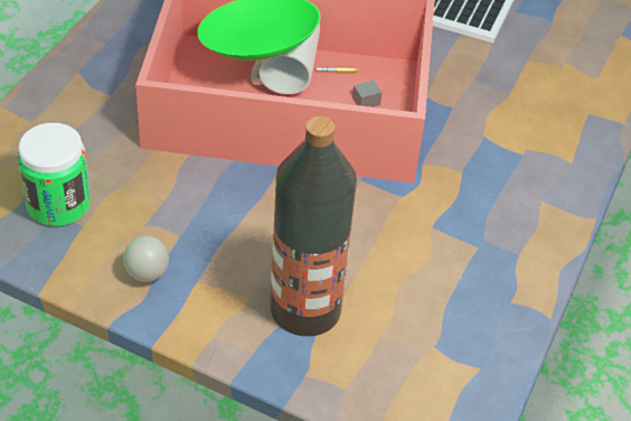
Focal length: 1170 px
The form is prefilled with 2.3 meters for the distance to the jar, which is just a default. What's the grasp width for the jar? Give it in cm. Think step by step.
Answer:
Depth ≈ 148.7 cm
Edge pixels: (21, 179), (86, 168)
Apparent size = √((86 − 21)² + (179 − 168)²) = 66 px
Actual size = depth × apparent size / focal length = 148.7 × 66 / 1170 = 8.4 cm
